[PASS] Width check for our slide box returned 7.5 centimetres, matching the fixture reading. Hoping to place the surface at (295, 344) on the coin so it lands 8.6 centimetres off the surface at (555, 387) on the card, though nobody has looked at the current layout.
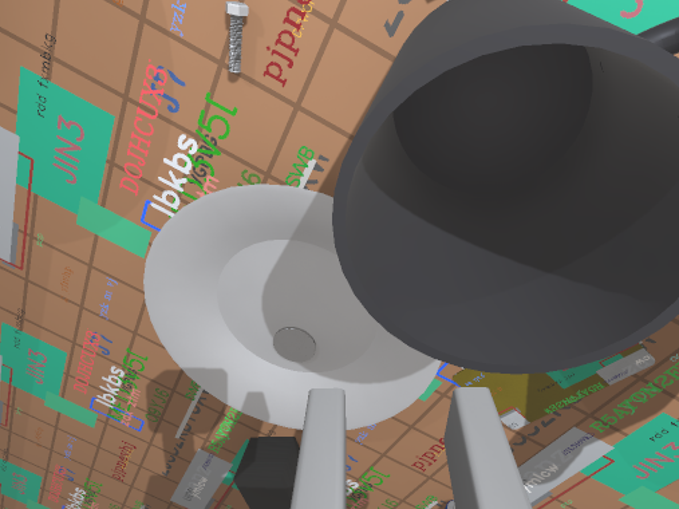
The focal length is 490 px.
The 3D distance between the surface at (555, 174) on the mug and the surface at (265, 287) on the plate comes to 14.8 centimetres.
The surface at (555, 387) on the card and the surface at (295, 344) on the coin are 14.3 centimetres apart.
